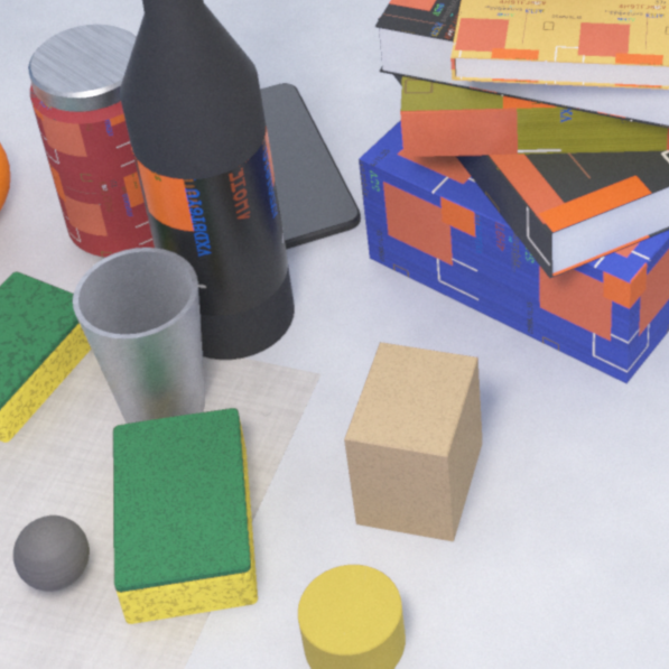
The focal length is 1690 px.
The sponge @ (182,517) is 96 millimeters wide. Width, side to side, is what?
96 millimeters
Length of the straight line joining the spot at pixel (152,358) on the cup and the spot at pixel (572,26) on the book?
384 millimeters
